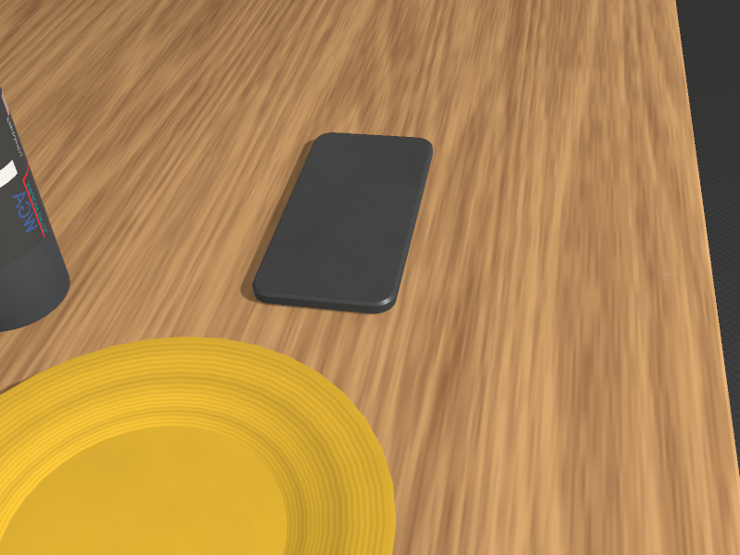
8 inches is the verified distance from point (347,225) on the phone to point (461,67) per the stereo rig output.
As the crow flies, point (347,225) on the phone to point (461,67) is 8 inches.
